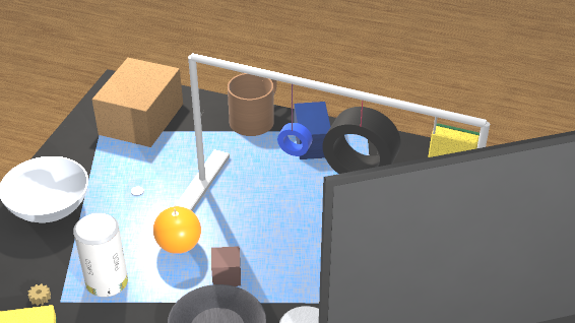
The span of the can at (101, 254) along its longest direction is 0.13 m.
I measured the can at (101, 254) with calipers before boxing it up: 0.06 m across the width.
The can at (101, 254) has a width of 0.06 m.
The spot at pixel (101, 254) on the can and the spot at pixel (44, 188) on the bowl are 0.28 m apart.
